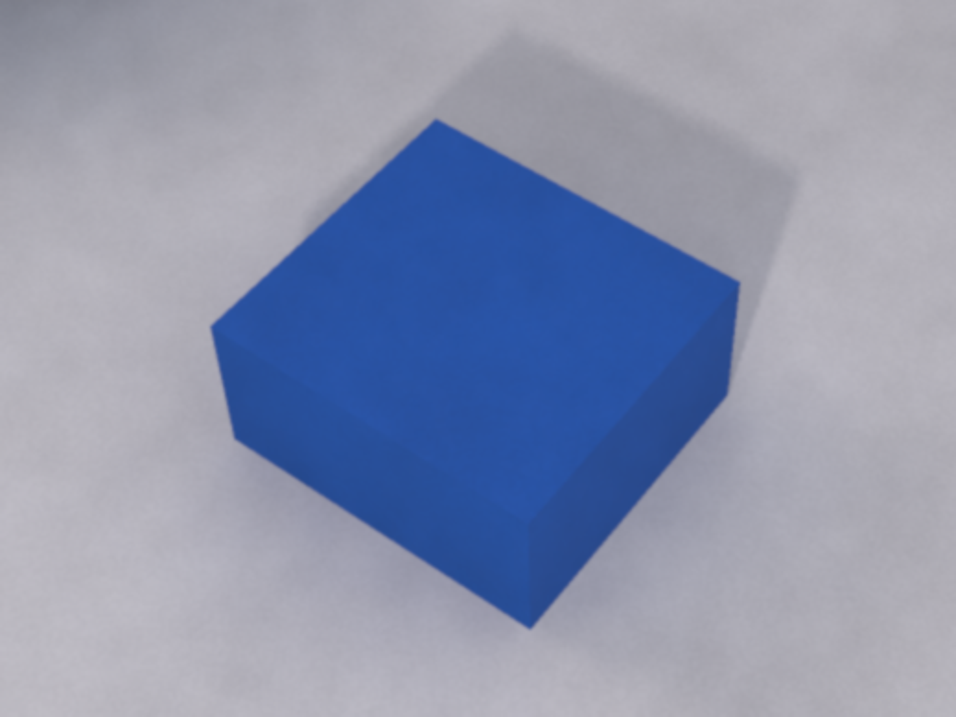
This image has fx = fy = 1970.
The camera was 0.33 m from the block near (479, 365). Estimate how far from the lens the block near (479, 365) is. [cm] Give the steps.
Distance ~ 33.0 cm (as stated)
So the depth is 33.0 cm.
